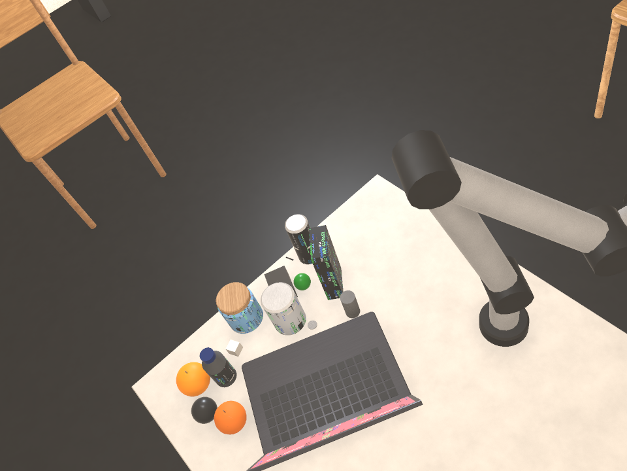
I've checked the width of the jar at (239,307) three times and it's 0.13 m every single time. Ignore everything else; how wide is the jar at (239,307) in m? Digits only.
0.13

